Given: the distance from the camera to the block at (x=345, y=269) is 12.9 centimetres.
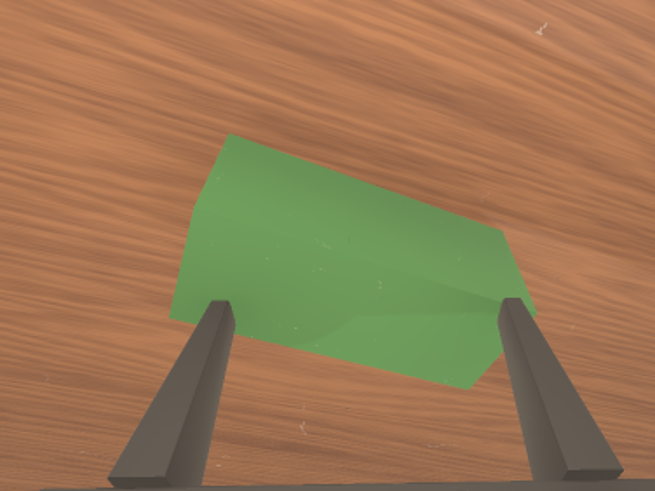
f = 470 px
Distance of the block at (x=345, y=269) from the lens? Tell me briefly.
The stated value is 12.9 centimetres.
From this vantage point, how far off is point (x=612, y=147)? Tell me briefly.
14.8 centimetres from the camera.
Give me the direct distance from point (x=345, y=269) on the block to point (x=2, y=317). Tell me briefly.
Straight line: 16 centimetres.
